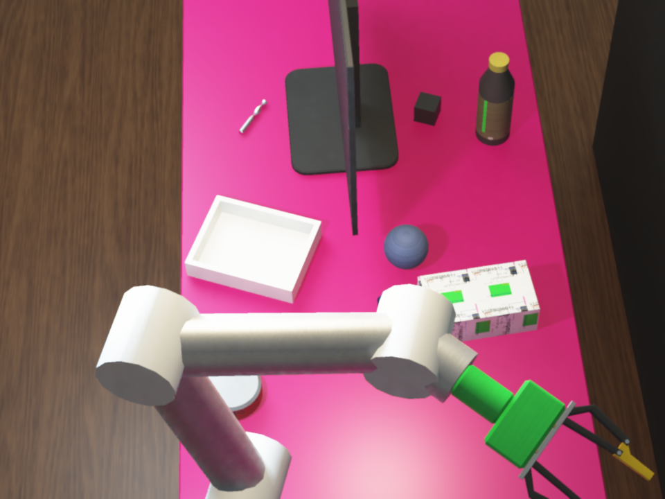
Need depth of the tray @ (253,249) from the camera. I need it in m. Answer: Roughly 2.24 m.
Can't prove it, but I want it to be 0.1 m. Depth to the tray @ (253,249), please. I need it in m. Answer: Approximately 2.24 m.
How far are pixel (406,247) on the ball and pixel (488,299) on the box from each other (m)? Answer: That's roughly 0.15 m.
